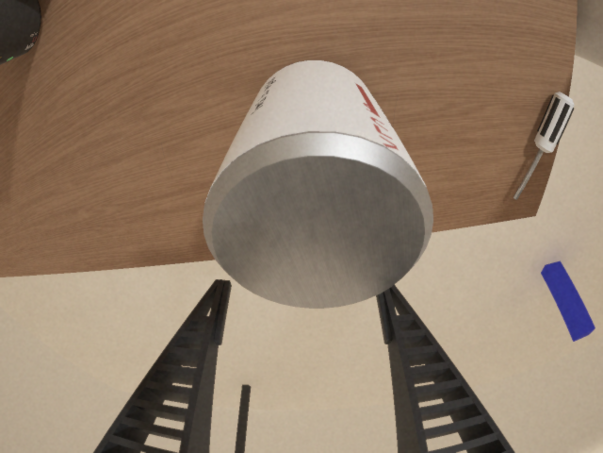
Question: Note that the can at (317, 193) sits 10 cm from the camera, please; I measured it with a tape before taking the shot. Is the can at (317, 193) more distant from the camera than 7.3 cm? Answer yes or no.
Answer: yes

